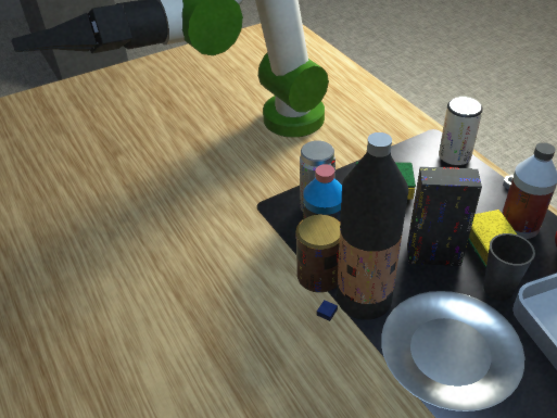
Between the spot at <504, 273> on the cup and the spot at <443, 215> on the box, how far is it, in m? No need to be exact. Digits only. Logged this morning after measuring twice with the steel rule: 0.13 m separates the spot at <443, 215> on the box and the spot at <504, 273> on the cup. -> 0.13
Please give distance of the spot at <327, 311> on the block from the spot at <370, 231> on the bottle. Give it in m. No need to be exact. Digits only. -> 0.2
